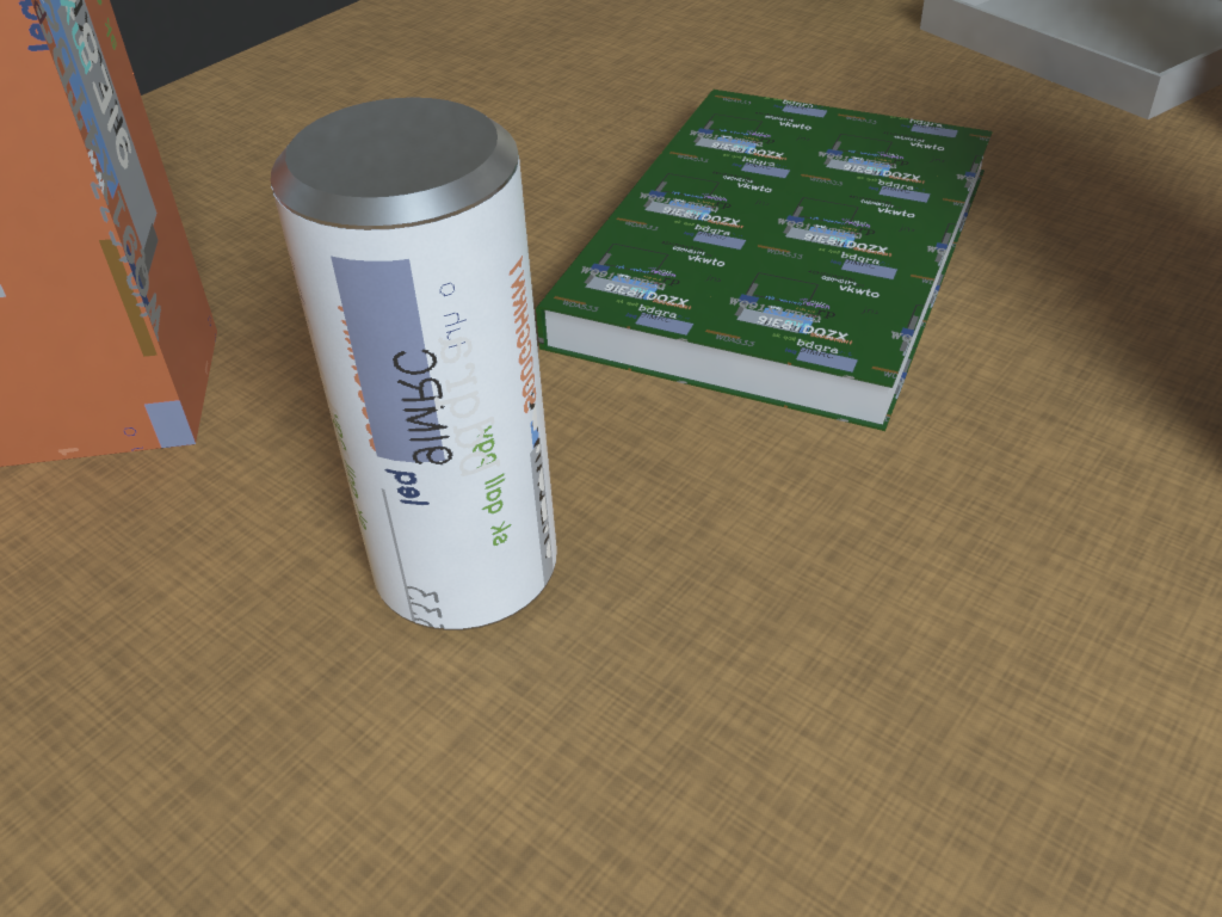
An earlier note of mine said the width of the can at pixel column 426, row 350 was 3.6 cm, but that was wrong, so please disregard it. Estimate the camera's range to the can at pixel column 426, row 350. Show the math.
Physical span ≈ 5.0 cm
Endpoints: (325, 390), (535, 335)
Apparent span = √((535 − 325)² + (390 − 335)²) = 217 px
Focal length ≈ 1150 px
Distance from the camera = focal length × physical span / apparent span = 1150 × 5.0 / 217 = 26.5 cm
